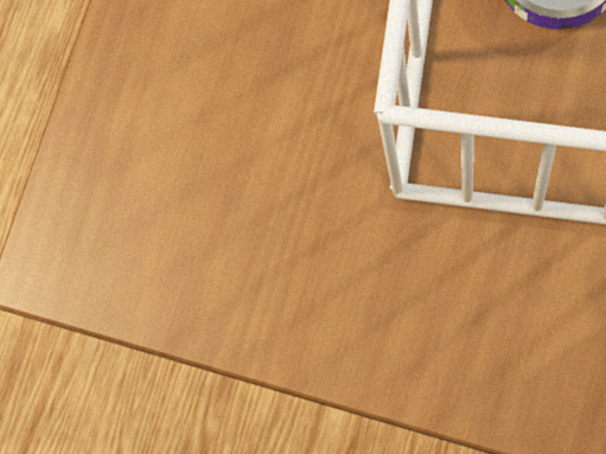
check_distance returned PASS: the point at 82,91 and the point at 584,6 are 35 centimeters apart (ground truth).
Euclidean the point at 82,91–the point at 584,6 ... 35 centimeters
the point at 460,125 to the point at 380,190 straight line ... 22.4 centimeters
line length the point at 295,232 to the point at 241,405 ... 90.5 centimeters
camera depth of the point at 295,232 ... 115.2 centimeters
